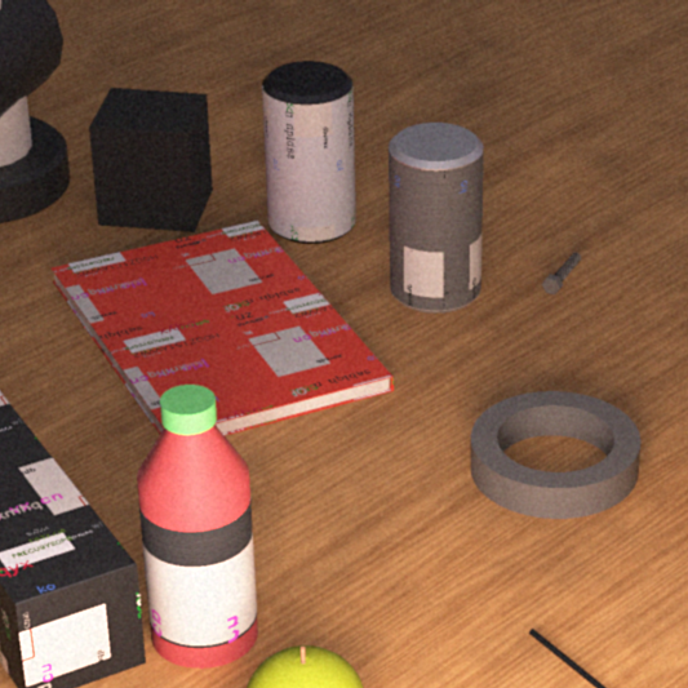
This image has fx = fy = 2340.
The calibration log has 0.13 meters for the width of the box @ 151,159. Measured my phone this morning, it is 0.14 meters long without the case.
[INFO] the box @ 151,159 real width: 0.13 meters
